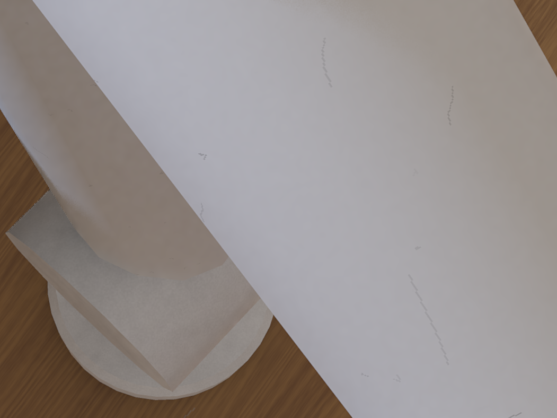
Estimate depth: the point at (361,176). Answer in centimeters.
Around 21.3 centimeters.

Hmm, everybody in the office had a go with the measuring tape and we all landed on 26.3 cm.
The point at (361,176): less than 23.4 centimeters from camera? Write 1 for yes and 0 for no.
0

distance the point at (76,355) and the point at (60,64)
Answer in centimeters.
Around 44.6 centimeters.

